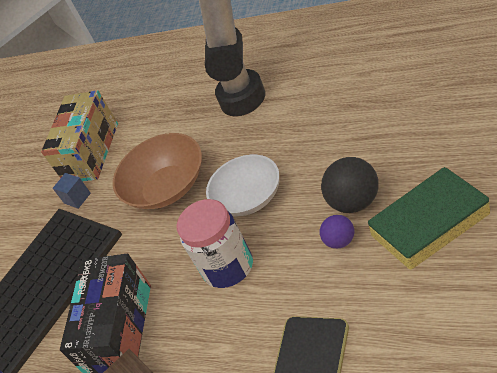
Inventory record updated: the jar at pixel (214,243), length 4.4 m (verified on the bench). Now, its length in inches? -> 4.4 m can't be right. It looks like about 4.4 inches.
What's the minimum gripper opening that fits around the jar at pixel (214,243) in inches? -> 2.6 inches
